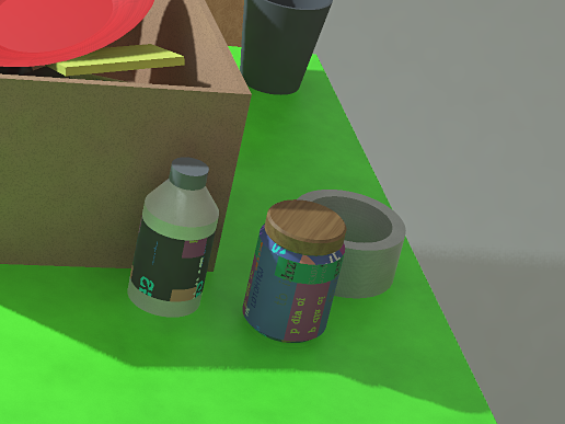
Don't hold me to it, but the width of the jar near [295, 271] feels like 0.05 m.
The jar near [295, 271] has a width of 0.07 m.
